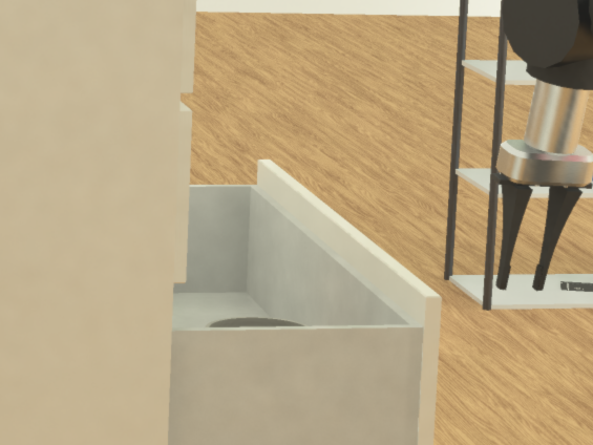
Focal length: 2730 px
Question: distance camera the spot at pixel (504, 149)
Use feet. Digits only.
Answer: 9.3

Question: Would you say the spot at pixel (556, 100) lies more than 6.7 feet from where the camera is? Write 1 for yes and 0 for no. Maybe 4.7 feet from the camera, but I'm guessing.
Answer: 1

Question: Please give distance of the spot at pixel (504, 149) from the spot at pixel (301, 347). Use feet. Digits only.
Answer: 2.9

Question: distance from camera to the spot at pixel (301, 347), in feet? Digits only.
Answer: 6.5

